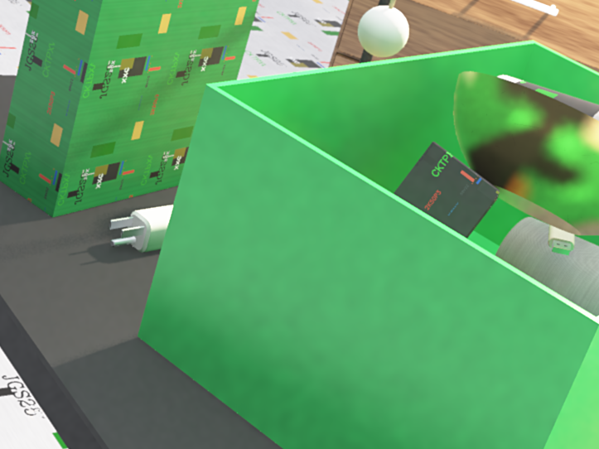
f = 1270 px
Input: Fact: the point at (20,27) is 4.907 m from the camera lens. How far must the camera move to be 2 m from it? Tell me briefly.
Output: That would be 2.907 m.
